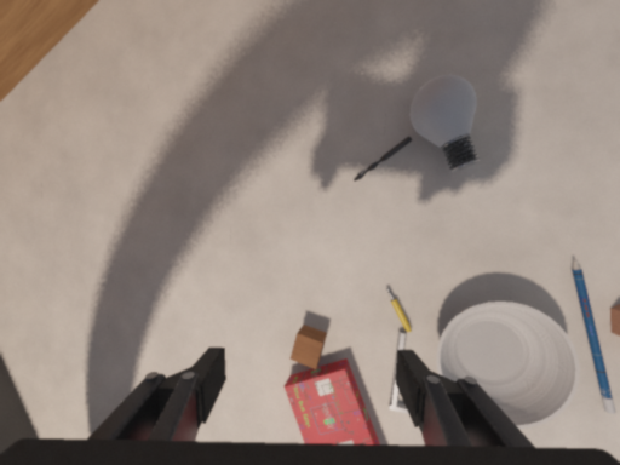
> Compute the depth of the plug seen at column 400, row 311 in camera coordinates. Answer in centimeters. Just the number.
28.5
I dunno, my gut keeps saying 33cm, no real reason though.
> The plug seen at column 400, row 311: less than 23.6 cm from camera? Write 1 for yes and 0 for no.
0
